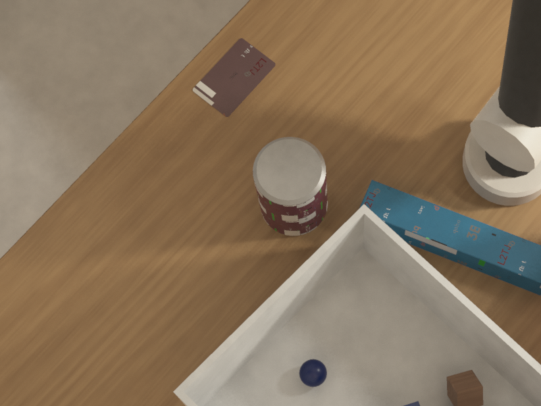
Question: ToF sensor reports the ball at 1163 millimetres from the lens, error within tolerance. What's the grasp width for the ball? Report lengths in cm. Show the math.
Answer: Distance from the camera ≈ 116.3 cm, as given
Edges: (299, 373), (326, 373)
Apparent size = 326 - 299 = 27 px
Focal length ≈ 1130 px
Real size = distance from the camera * apparent size / focal length = 116.3 * 27 / 1130 = 2.8 cm
